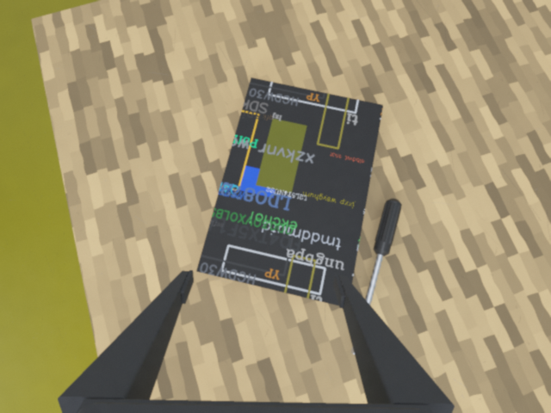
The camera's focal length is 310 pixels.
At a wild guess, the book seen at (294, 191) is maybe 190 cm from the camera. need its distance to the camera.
25.4 cm
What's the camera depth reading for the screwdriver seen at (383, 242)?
24.7 cm
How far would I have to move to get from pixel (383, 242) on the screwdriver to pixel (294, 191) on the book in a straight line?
8.2 cm
